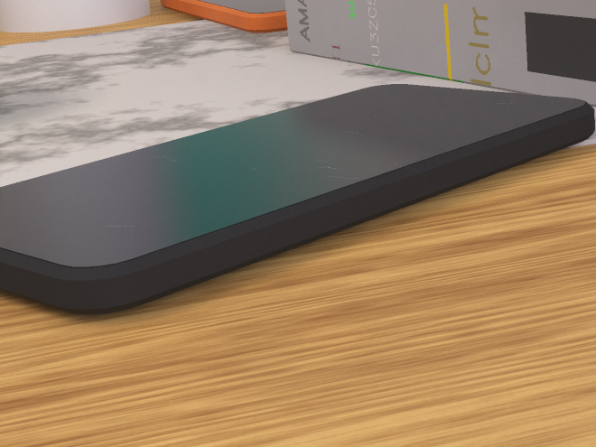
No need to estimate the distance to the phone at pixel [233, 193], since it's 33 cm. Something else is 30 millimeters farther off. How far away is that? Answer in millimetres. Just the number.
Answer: 360
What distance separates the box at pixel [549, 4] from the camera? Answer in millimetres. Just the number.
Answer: 448
